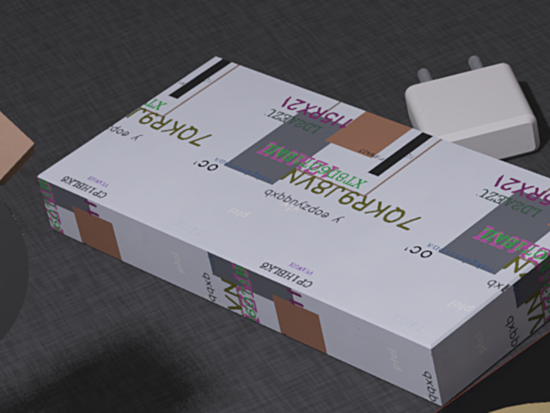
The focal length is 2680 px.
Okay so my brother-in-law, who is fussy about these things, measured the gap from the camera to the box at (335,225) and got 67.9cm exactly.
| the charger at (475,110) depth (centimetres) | 72.3 |
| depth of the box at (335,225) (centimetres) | 67.9 |
